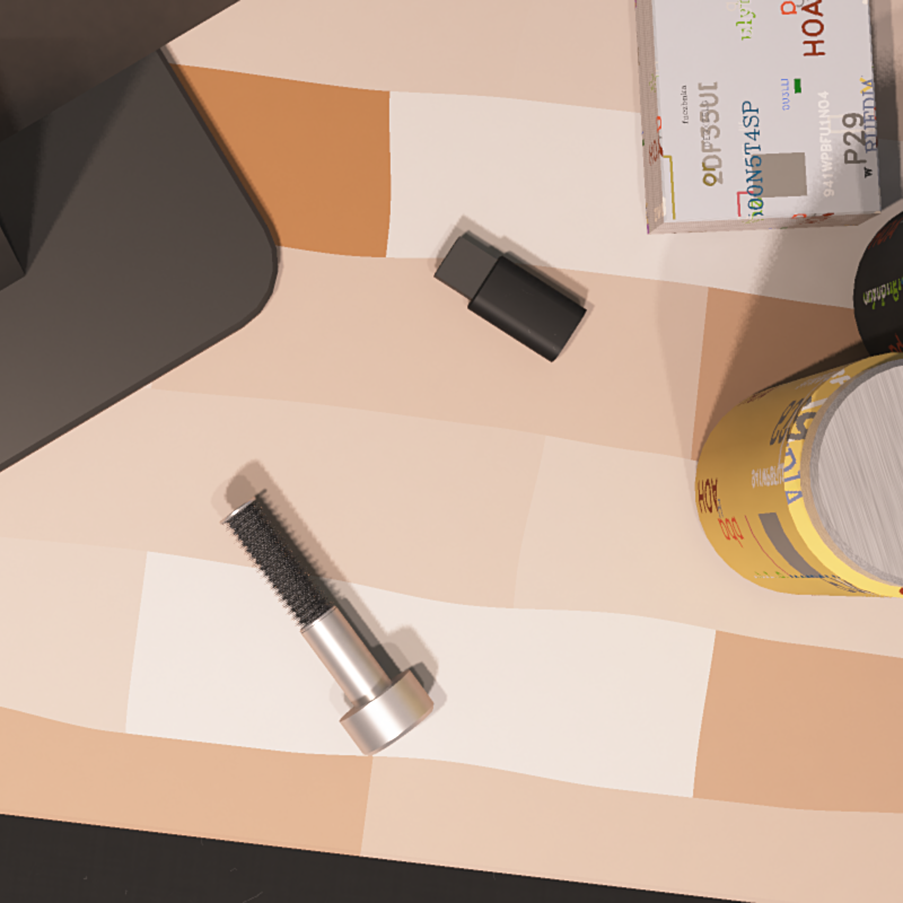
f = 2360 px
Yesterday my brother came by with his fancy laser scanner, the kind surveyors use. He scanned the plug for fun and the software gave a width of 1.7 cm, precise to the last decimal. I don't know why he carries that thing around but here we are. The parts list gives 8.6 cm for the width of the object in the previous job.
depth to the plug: 63.6 cm
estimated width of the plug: 1.7 cm
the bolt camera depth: 62.4 cm
